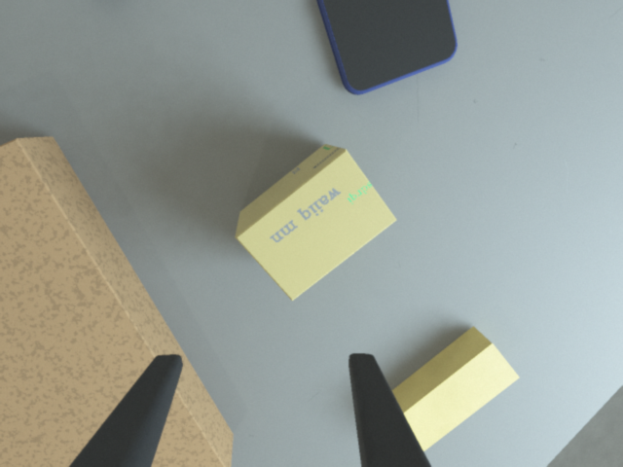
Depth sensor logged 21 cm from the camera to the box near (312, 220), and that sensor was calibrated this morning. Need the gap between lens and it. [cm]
21 cm
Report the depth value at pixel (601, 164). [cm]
29.8 cm
